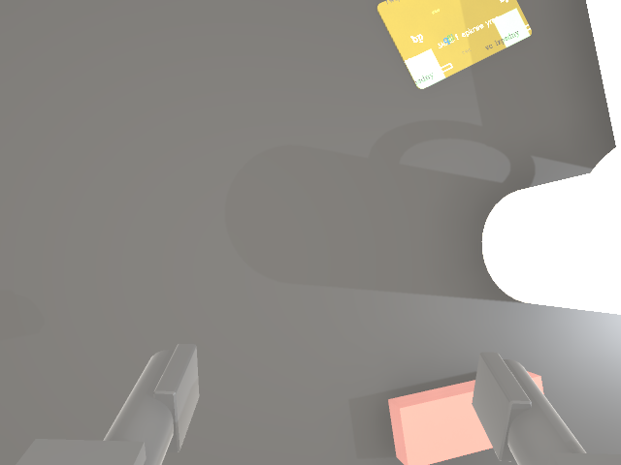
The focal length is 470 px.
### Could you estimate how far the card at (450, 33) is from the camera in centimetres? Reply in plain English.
27.2 centimetres or so.

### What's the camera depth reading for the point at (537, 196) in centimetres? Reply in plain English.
I'd say 23.8 centimetres.

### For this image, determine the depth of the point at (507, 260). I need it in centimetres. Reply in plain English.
Estimated at 24.7 centimetres.

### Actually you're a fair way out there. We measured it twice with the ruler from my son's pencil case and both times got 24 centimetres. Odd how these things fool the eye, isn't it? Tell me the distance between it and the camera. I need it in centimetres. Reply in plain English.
It's 24 centimetres, as stated.

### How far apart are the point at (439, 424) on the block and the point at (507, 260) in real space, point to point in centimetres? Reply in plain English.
9 centimetres

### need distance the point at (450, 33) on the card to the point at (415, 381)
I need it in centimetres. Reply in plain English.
It comes to 19.4 centimetres.

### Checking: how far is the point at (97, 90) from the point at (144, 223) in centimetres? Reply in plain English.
I get 6.7 centimetres.

